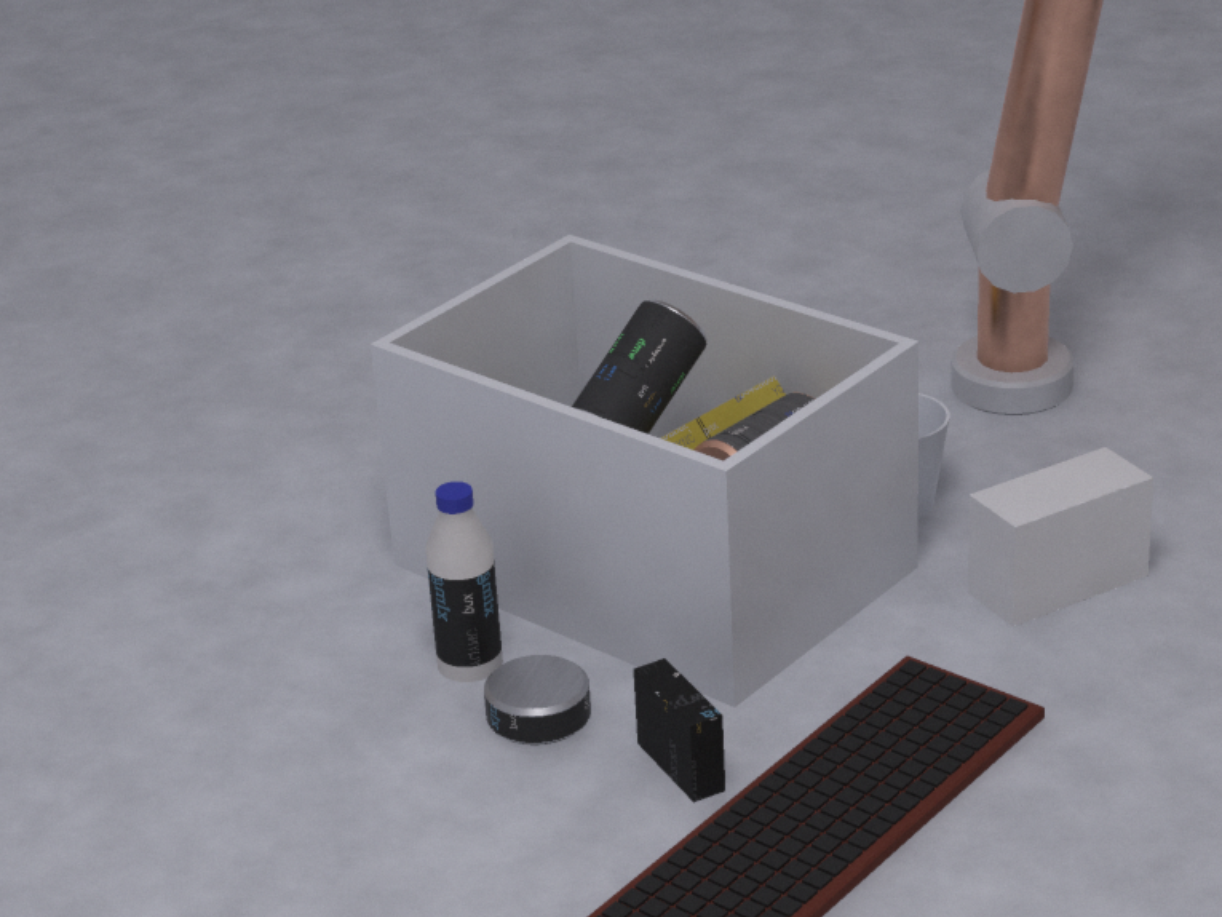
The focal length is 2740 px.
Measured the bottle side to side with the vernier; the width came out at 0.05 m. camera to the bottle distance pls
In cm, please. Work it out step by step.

True span = 5.0 cm (your figure)
Opposite edges: (430, 584), (494, 578)
Span in pixels = sqrt((494 - 430)**2 + (584 - 578)**2) = 64 px
Depth = focal length * true span / span in pixels = 2740 * 5.0 / 64 = 214.1 cm
